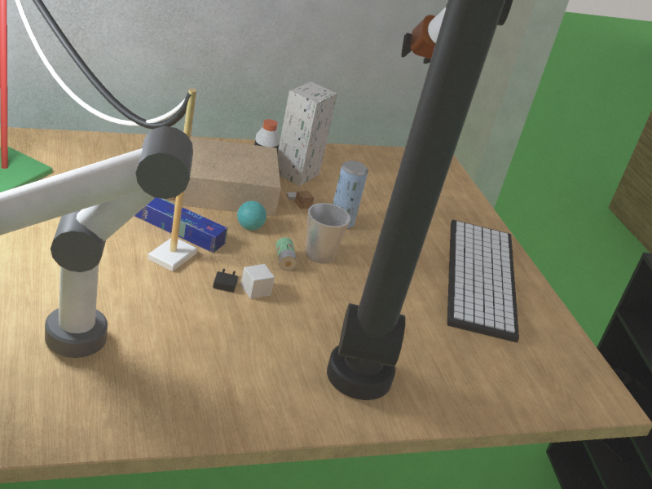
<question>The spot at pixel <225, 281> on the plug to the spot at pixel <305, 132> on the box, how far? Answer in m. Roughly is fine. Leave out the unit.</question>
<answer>0.4</answer>
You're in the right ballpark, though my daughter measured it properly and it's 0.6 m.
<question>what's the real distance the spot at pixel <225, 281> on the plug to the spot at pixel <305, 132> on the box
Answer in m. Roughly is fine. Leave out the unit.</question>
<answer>0.6</answer>
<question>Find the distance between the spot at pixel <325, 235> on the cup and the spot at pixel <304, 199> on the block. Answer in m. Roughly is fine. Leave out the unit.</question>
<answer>0.3</answer>
